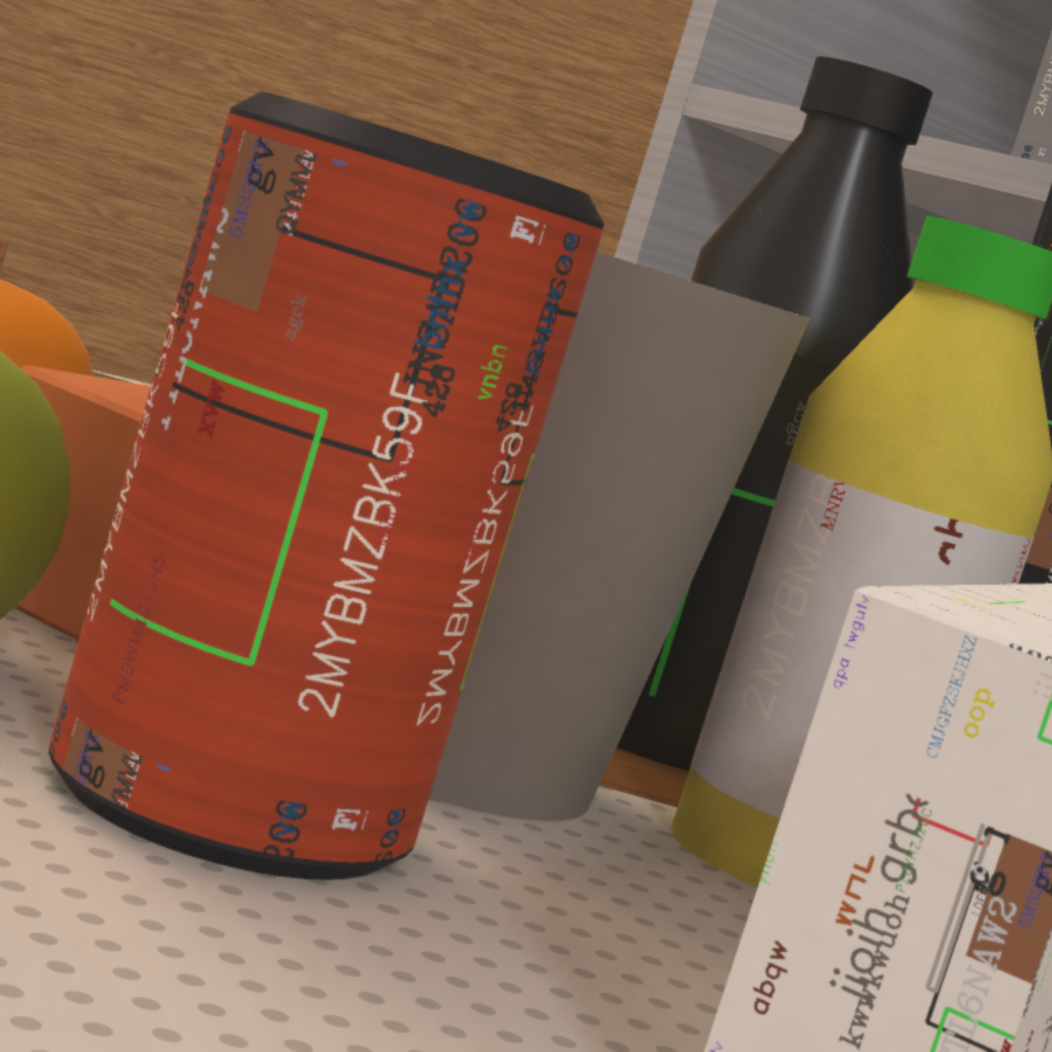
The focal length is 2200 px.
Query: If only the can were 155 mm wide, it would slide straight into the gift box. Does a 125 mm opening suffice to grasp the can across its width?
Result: Yes.
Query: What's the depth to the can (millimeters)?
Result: 348
